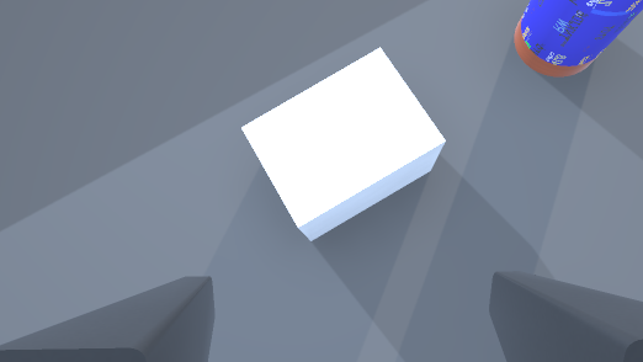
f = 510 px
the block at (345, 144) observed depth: 251 mm
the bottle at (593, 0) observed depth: 237 mm
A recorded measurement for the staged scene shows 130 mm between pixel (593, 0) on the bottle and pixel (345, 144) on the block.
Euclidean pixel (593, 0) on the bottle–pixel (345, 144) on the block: 130 mm
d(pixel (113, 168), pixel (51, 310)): 92 mm
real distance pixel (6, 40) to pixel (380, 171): 283 mm
